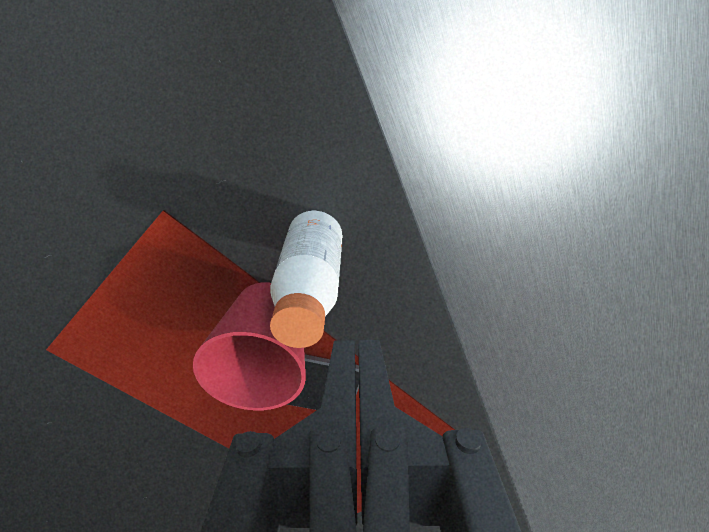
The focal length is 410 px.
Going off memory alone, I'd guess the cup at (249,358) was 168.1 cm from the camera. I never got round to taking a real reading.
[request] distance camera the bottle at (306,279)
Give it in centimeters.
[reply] 23.9
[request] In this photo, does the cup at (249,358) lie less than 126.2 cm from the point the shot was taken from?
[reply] yes
